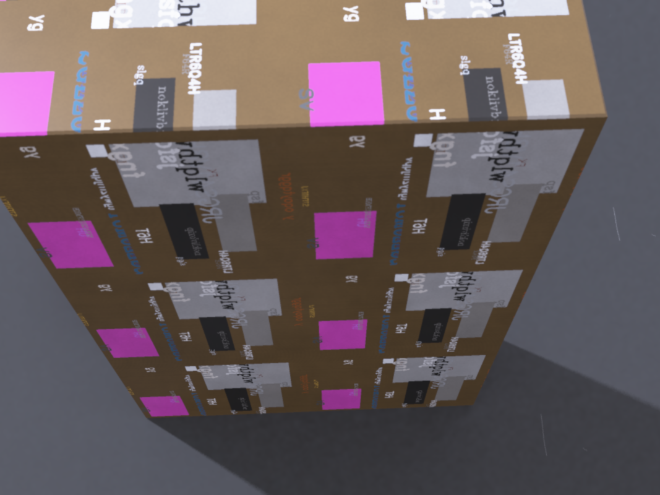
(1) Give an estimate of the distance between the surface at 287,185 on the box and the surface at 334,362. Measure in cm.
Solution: Roughly 18 cm.
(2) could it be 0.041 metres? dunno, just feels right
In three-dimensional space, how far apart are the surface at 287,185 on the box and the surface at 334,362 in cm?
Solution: Roughly 18 cm.
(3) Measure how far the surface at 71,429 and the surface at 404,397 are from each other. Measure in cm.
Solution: Roughly 19.9 cm.
